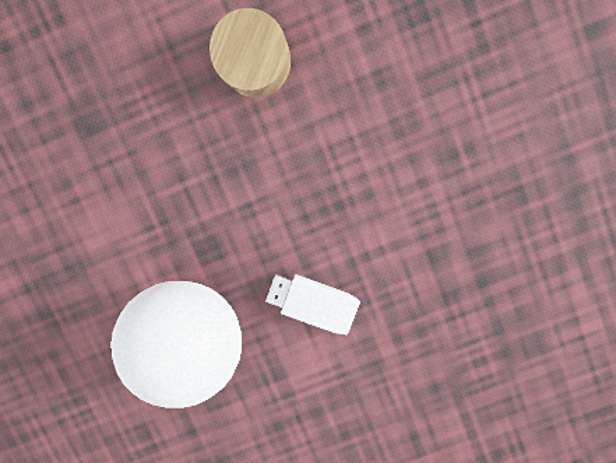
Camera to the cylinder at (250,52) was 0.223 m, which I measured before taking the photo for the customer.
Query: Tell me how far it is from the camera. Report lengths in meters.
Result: 0.223 m
